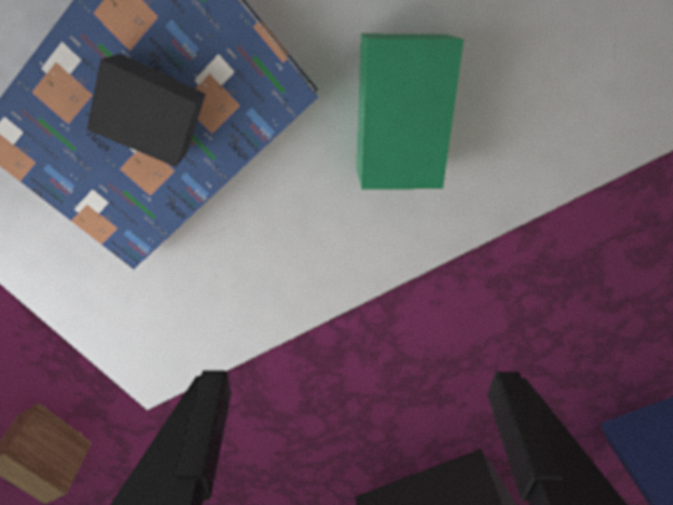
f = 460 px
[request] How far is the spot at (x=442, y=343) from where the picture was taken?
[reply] 156.2 centimeters
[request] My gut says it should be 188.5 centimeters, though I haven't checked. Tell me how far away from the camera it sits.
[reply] 156.2 centimeters
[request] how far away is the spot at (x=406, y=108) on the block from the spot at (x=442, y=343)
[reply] 134.6 centimeters
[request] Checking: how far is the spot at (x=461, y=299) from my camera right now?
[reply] 147.9 centimeters
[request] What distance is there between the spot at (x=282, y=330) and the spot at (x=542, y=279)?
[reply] 122.2 centimeters
